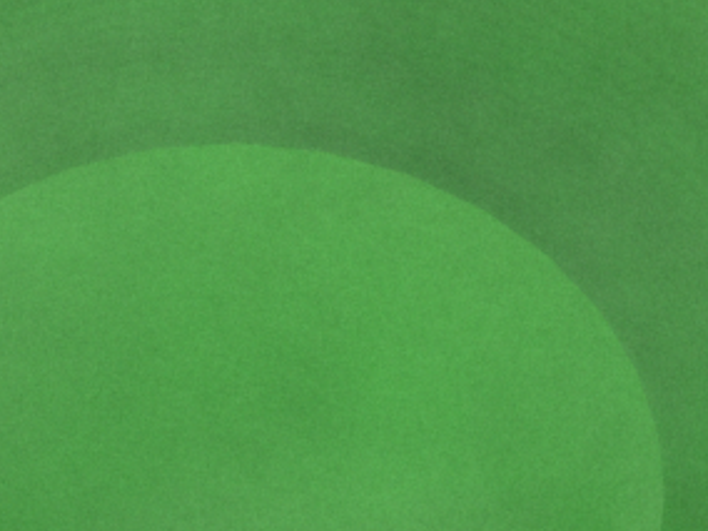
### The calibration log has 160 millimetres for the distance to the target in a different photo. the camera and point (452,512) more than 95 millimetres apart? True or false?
True

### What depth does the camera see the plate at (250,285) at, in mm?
102 millimetres

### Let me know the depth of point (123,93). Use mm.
88 millimetres

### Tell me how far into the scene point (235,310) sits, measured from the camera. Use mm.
103 millimetres

